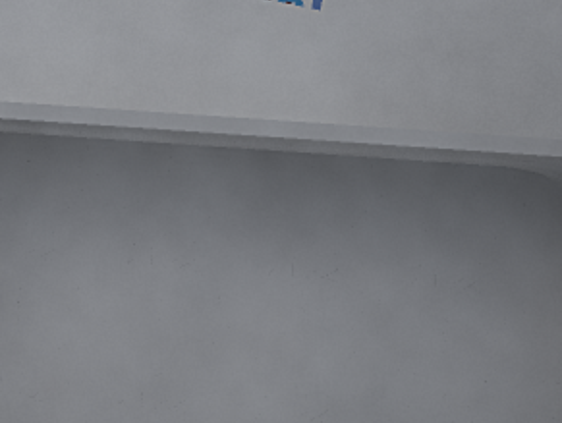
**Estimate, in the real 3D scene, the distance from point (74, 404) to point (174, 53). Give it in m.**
About 0.132 m

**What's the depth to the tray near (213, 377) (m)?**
About 0.22 m

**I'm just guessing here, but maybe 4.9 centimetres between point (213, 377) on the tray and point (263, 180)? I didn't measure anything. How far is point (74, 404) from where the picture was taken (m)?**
About 0.215 m

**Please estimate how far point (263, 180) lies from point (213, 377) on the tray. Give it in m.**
About 0.073 m

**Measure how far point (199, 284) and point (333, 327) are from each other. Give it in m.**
About 0.05 m

